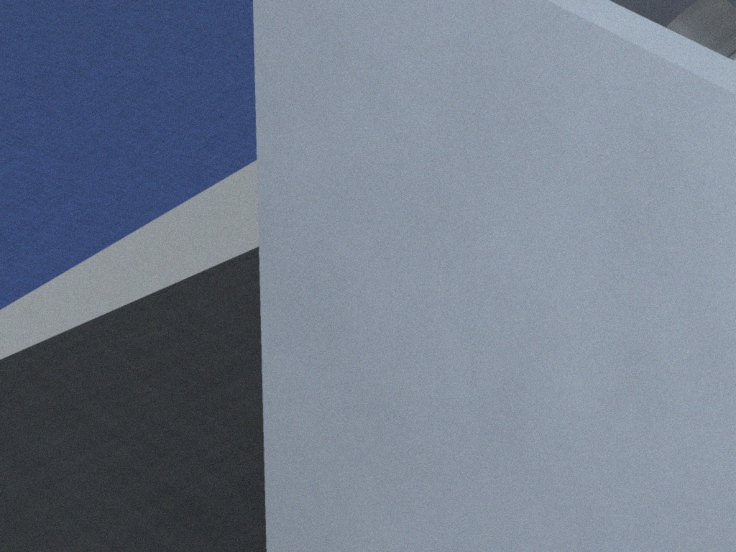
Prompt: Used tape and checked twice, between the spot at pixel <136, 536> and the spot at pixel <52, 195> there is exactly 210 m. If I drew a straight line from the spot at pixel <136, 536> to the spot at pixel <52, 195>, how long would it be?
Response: That 210 m doesn't fit this picture. I'd estimate 210 centimetres.

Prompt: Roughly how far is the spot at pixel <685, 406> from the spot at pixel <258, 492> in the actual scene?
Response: 26.3 centimetres

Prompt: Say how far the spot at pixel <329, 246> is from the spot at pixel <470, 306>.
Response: 5 centimetres

